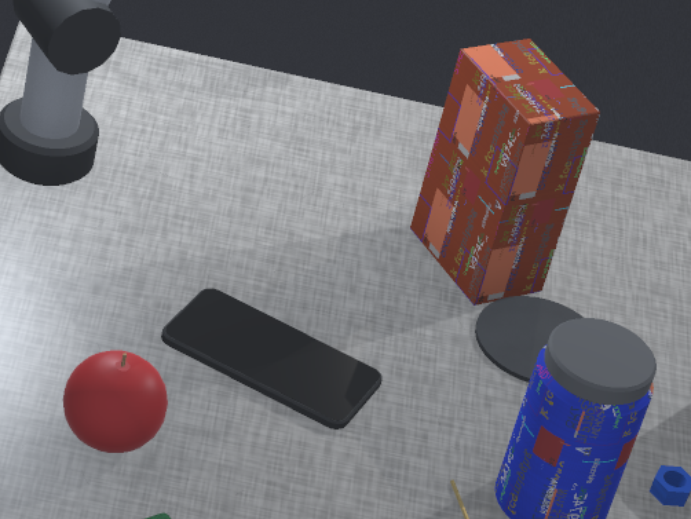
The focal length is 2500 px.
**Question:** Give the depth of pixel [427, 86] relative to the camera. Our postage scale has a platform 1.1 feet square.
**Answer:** It's roughly 12.1 feet from the lens.

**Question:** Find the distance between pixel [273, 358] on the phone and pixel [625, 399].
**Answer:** Around 0.9 feet.

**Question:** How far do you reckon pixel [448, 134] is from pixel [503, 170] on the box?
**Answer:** roughly 0.2 feet

